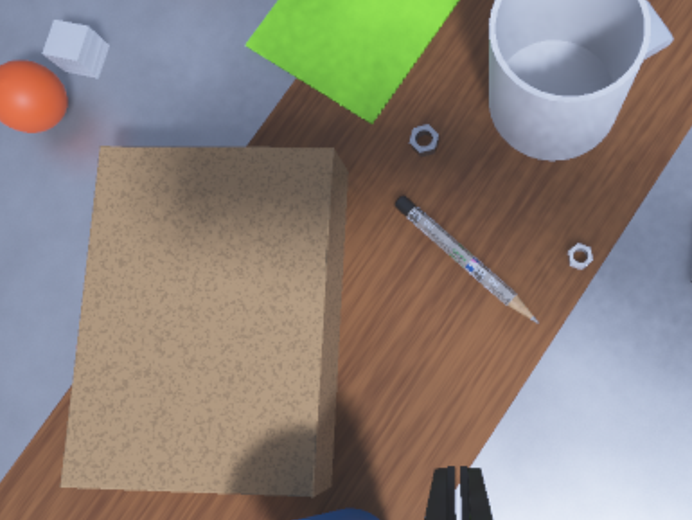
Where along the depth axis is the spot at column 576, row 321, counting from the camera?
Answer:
37.5cm
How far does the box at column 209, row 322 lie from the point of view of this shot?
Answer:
37.5cm
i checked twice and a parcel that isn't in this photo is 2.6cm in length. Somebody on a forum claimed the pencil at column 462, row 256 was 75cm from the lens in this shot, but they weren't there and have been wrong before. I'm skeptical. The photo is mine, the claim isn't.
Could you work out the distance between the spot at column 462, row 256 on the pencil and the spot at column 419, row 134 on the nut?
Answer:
8.2cm
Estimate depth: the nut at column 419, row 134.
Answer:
41.2cm
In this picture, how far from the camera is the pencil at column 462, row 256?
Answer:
38.8cm
